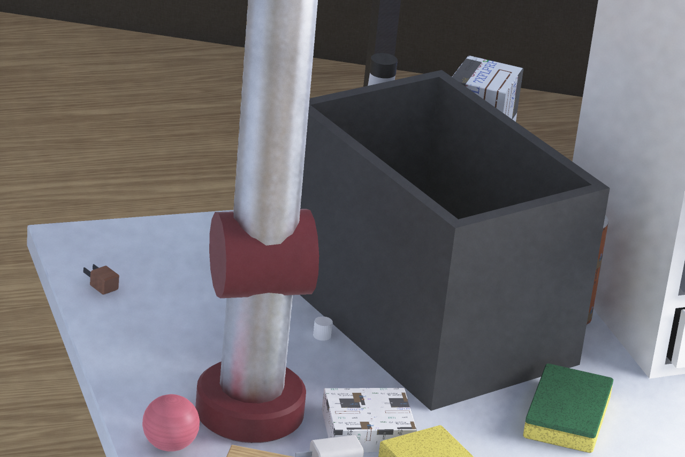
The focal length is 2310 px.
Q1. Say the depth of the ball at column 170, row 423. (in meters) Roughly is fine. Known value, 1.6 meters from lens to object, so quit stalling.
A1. 1.6 meters

